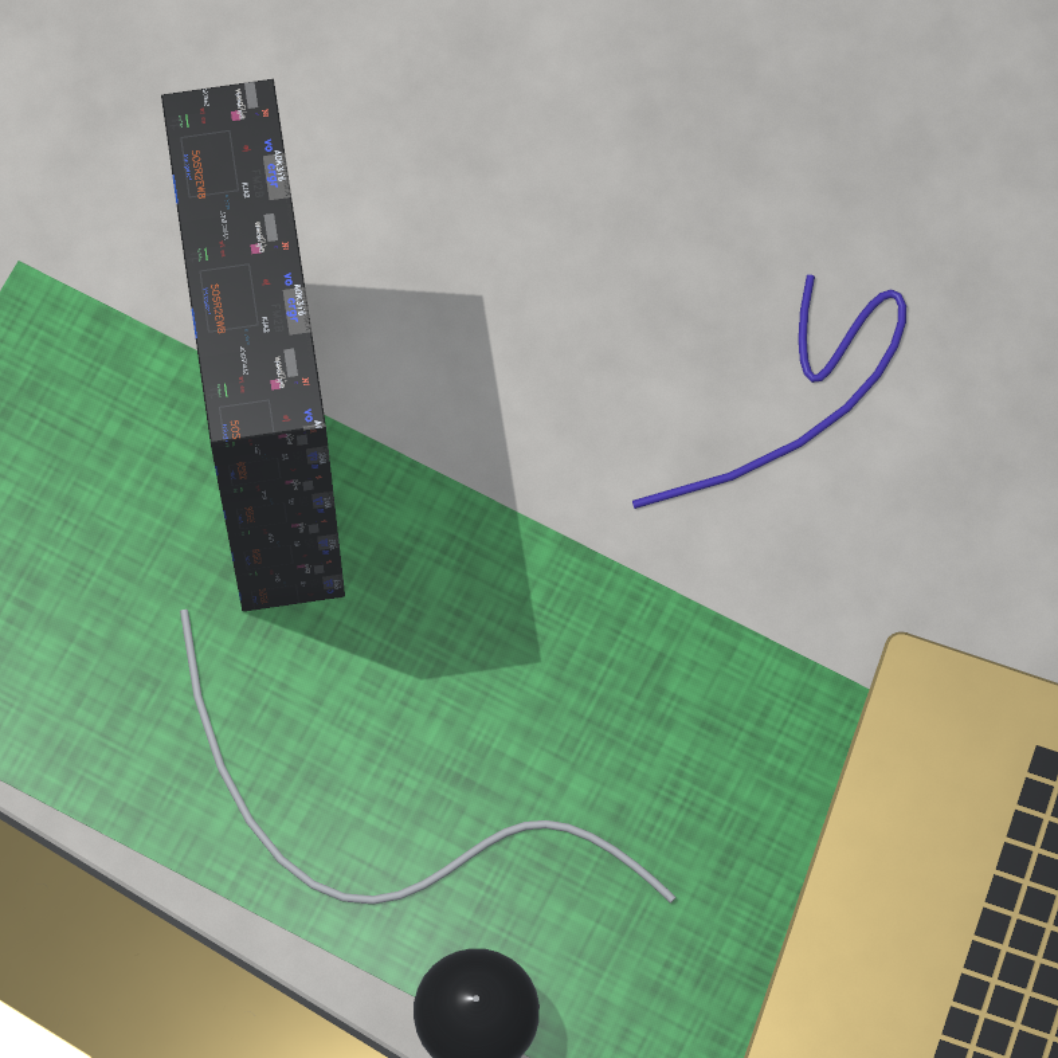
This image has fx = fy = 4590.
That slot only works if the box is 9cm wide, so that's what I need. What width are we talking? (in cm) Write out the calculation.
Depth: about 225.9 cm
Edges: (197, 353), (311, 337)
Size in the image = sqrt((311 - 197)^2 + (353 - 337)^2) = 115 px
Actual size = depth * size in the image / focal length = 225.9 * 115 / 4590 = 5.7 cm
